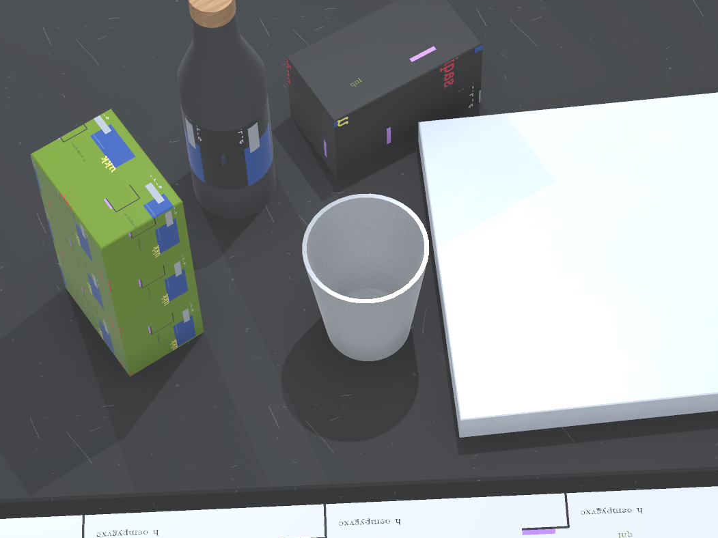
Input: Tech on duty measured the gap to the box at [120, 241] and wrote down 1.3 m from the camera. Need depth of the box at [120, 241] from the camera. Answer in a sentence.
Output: Seen from the camera, the box at [120, 241] lies at a depth of 1.3 m.
